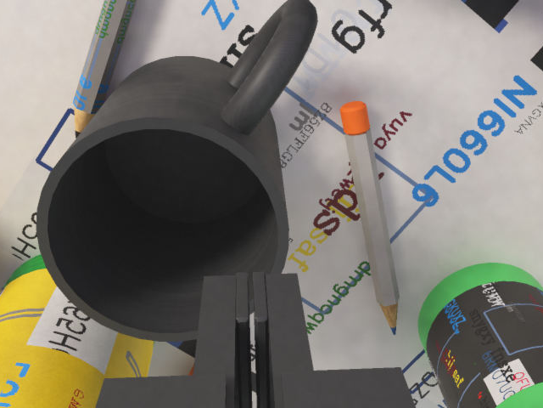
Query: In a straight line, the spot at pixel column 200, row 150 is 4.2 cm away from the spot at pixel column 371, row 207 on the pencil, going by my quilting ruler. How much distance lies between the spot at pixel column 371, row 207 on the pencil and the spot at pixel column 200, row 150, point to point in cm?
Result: From what you told me, 4.2 cm.
